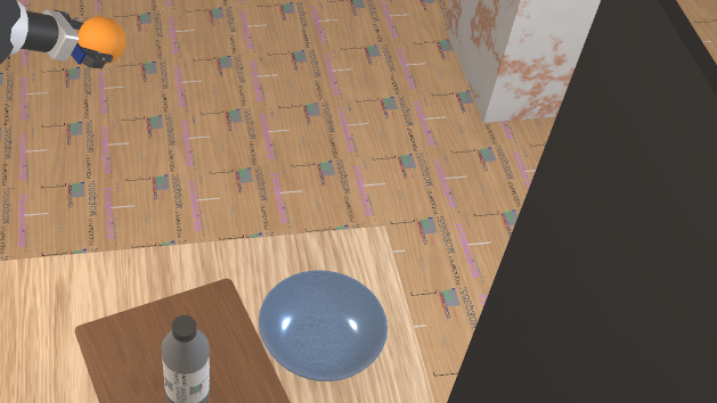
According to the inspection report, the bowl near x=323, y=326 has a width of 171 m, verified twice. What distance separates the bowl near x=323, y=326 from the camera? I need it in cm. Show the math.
171 m can't be right, so I'll go by the picture.
True size ≈ 17.1 cm
Edges: (259, 325), (386, 325)
Size in the image = 386 − 259 = 127 px
Focal length ≈ 980 px
Depth = focal length × true size ÷ size in the image = 980 × 17.1 ÷ 127 = 132.0 cm
